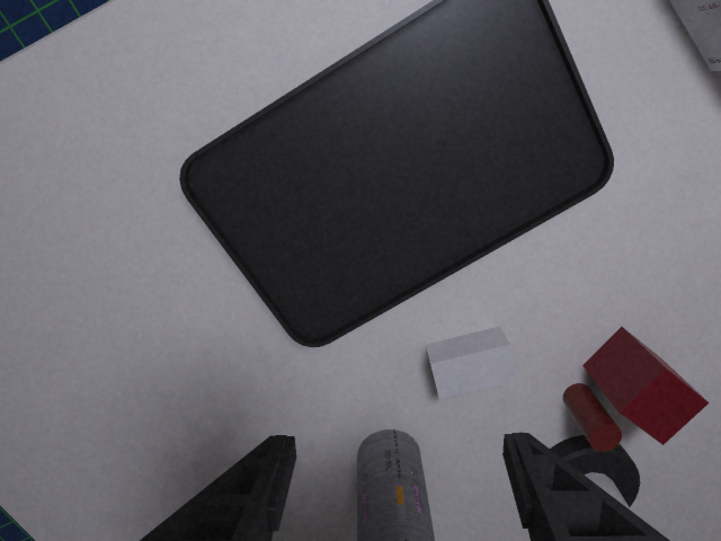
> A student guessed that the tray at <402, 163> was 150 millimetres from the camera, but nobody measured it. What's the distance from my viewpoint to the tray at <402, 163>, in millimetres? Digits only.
366
